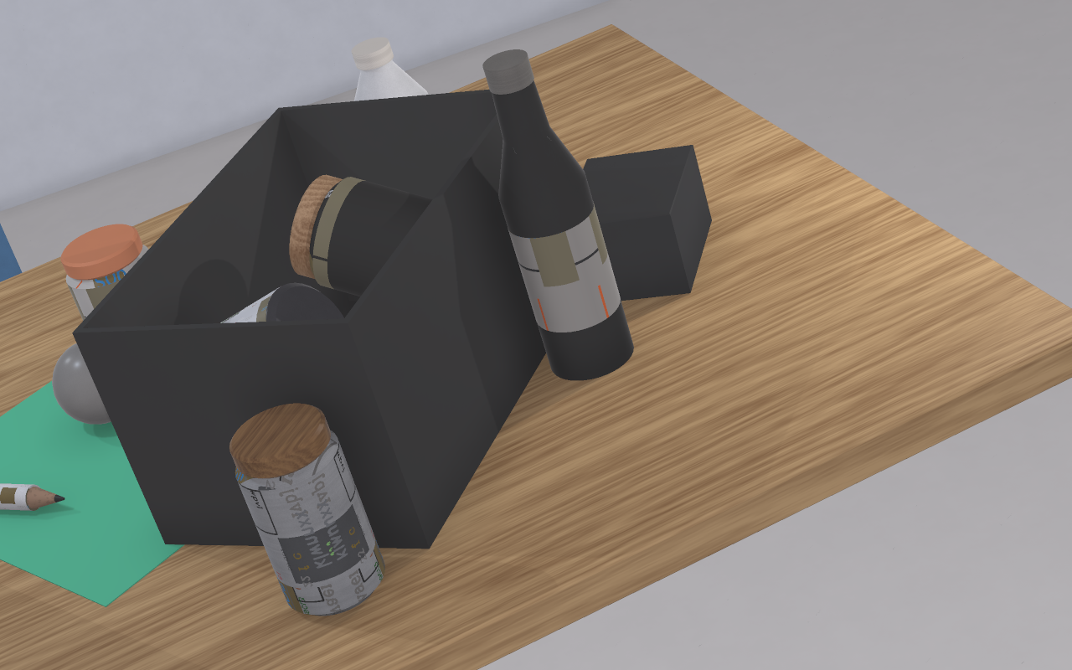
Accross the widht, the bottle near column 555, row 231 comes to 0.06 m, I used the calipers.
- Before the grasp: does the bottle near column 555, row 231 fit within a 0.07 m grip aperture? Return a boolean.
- True
